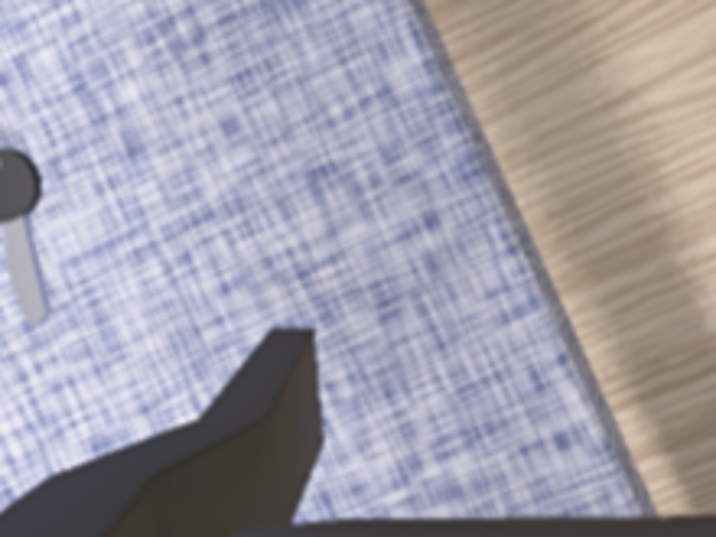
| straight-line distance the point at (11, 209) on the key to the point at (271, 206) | 6.9 cm |
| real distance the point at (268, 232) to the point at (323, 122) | 3.2 cm |
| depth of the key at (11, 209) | 27.7 cm |
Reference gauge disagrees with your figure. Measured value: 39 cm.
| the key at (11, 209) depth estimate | 39 cm |
